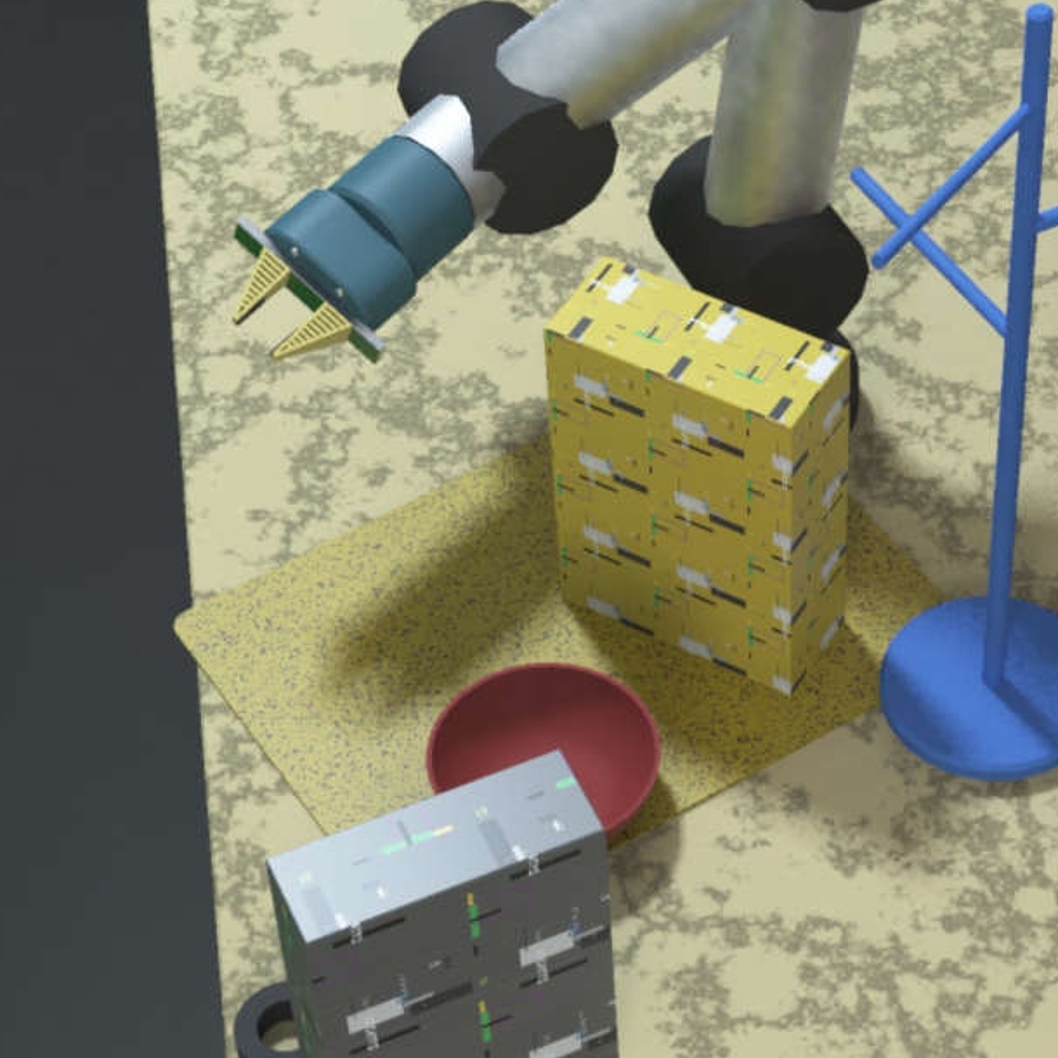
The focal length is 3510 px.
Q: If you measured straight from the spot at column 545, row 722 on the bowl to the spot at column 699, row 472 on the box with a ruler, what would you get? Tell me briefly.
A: It's about 0.18 m.
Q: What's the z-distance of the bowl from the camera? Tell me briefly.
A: The camera is 1.99 m from the bowl.
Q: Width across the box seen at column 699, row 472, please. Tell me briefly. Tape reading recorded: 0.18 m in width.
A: The stated value is 0.18 m.
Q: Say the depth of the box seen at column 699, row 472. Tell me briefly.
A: It's 1.93 m away.
